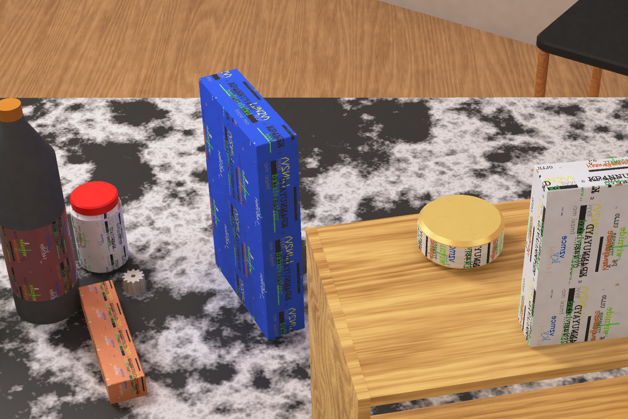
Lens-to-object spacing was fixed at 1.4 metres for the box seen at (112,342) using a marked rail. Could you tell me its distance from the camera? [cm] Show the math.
Depth = 140.0 cm, as given
There's nothing to calculate: the depth is 140.0 cm.
